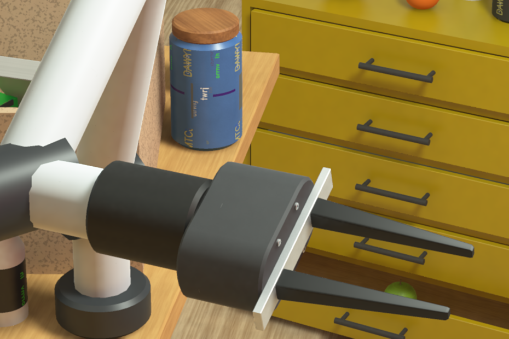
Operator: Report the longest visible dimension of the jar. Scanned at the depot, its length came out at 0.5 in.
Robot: It looks closer to 0.5 ft, so I'd double-check that 0.5 in.
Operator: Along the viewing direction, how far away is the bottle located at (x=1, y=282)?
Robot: 5.3 ft or so.
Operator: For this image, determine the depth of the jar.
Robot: Maybe 6.3 ft.
